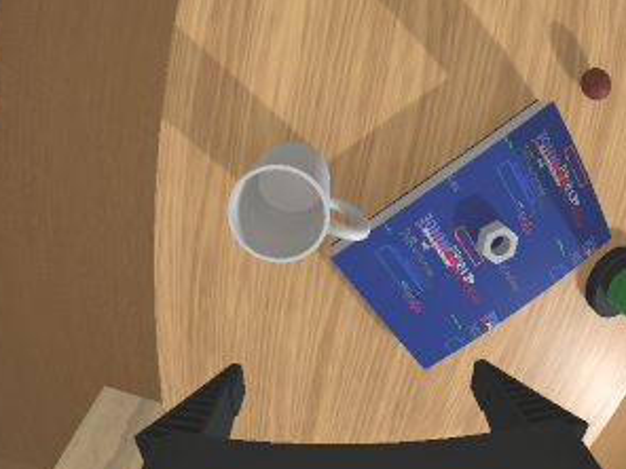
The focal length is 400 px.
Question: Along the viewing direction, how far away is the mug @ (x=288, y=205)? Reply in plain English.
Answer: The mug @ (x=288, y=205) sits about 36.4 cm away.

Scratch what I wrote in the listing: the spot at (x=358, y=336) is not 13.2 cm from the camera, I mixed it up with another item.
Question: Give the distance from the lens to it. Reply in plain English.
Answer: That's 42 cm.

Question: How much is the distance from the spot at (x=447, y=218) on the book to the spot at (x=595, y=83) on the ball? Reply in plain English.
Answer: Close to 19.5 cm.

